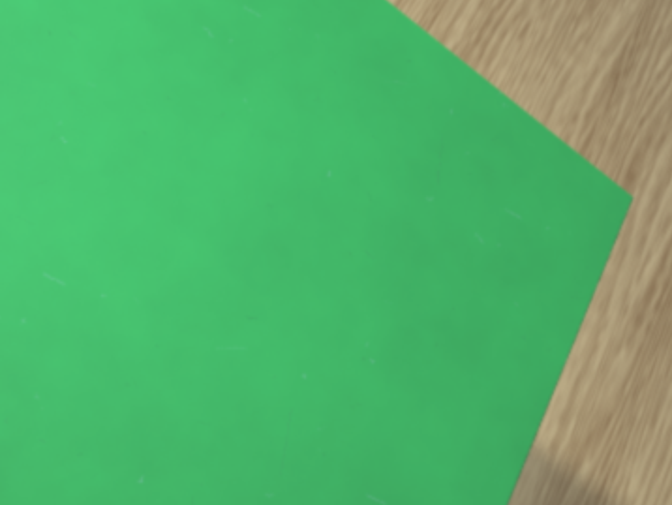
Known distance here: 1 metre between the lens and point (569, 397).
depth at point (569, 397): 1 metre
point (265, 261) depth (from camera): 0.29 metres
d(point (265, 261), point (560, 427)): 0.77 metres
